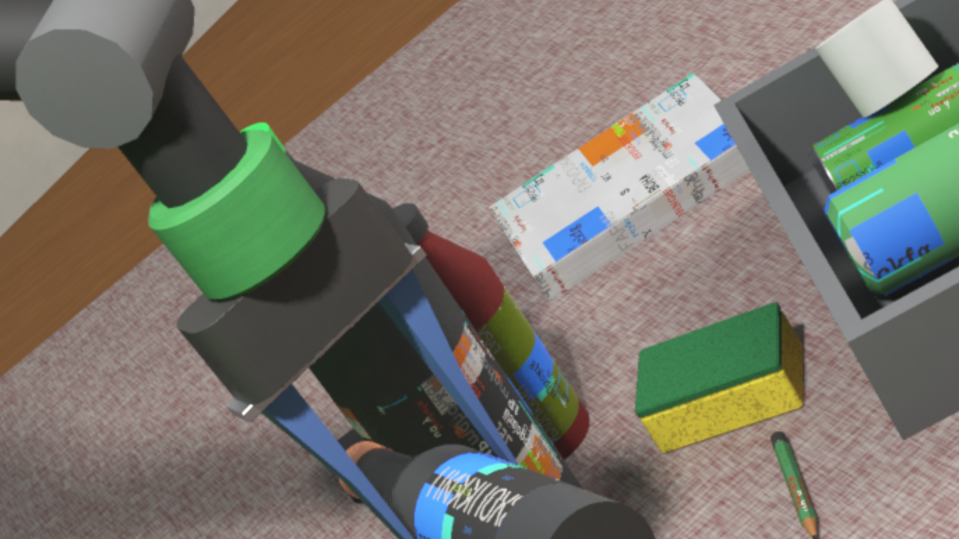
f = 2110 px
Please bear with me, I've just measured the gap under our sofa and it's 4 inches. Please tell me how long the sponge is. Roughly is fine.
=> 4 inches.
